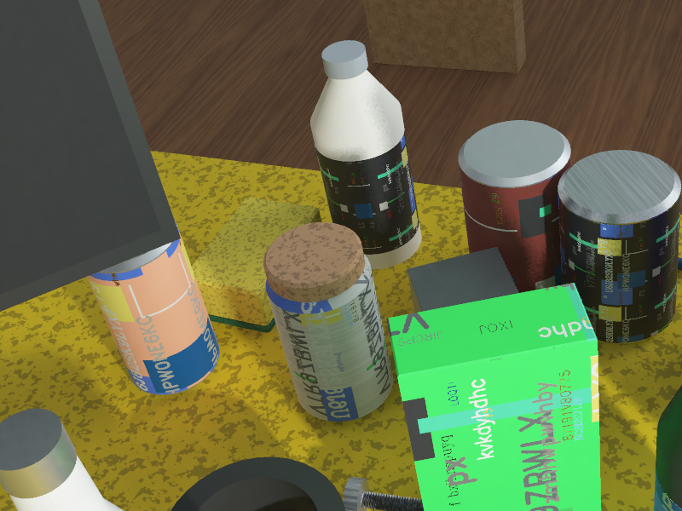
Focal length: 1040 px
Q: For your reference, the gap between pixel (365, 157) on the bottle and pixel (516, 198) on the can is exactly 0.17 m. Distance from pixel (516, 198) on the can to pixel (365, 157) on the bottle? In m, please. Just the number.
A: 0.17
